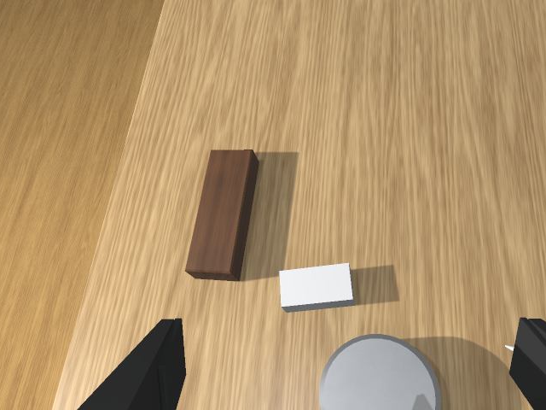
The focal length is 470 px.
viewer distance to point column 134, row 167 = 51 cm
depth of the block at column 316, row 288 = 38 cm
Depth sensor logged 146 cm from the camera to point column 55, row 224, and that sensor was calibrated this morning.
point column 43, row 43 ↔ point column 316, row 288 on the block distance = 185 cm
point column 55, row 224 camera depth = 146 cm
